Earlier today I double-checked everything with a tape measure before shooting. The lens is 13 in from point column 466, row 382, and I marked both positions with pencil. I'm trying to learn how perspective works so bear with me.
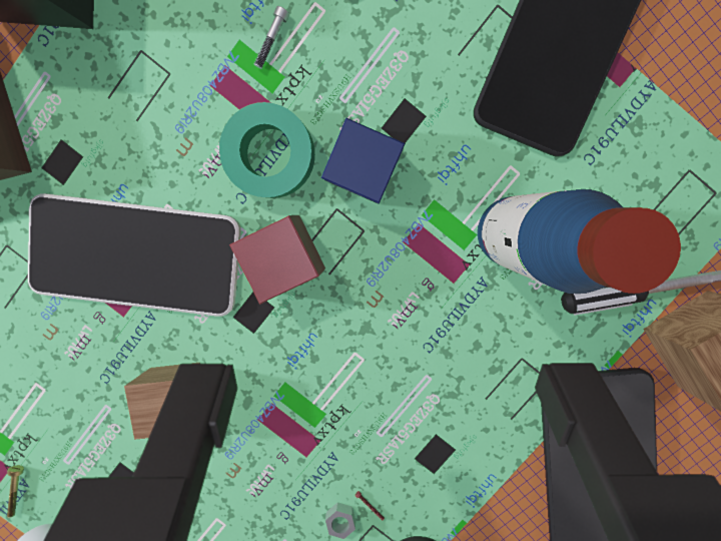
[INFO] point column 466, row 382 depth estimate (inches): 13
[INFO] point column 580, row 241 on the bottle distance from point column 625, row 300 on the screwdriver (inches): 6
